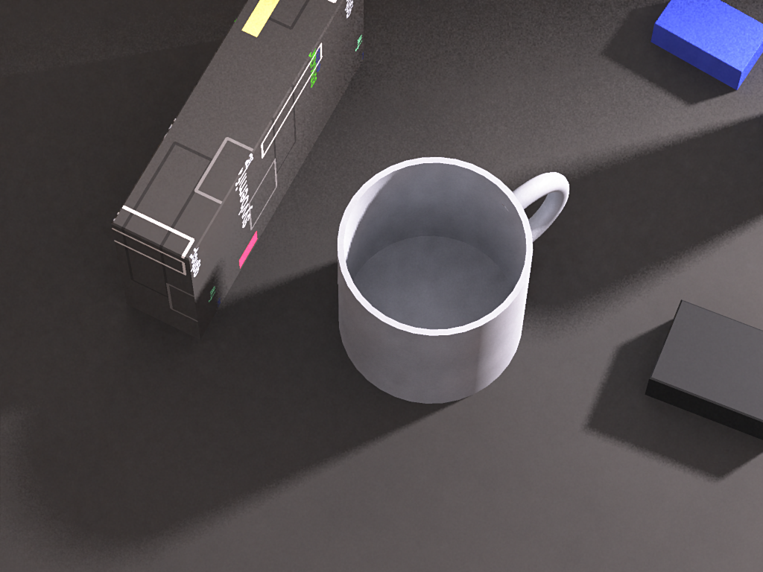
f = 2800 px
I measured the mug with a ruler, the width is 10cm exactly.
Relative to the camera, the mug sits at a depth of 150cm.
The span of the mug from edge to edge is 10cm.
